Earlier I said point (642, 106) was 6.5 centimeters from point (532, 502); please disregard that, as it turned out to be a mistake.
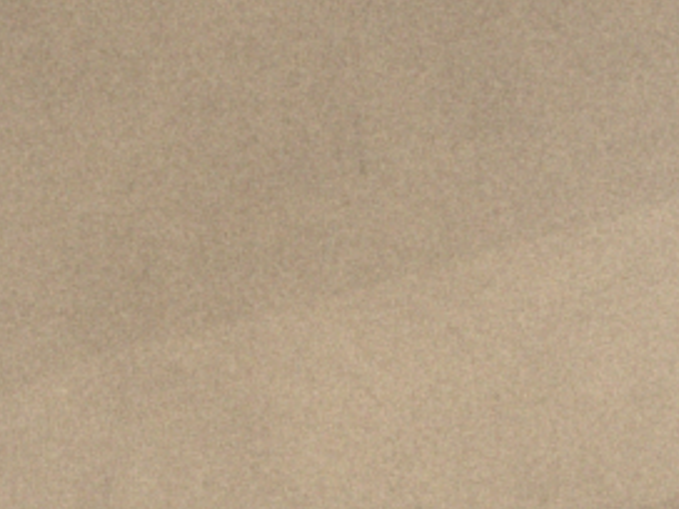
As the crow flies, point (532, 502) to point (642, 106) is 7.4 centimeters.
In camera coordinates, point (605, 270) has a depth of 23.8 centimeters.
